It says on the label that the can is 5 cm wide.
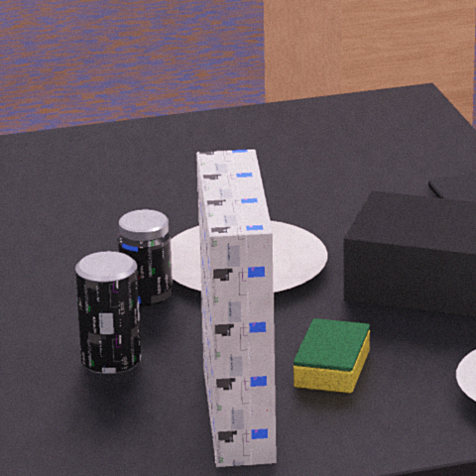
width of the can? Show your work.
True span ≈ 5.0 cm (your figure)
Answer: 5.0 cm
